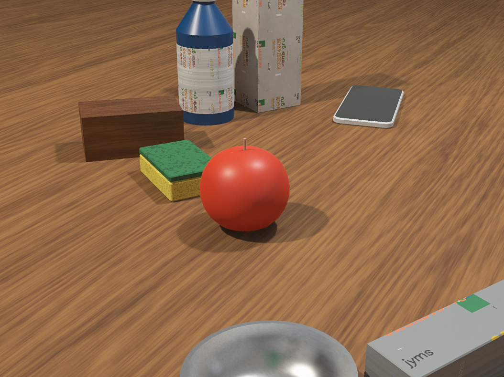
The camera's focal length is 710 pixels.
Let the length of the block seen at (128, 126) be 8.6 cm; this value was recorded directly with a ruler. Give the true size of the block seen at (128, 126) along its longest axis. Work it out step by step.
True span ≈ 8.6 cm (your figure)
So the length is 8.6 cm.
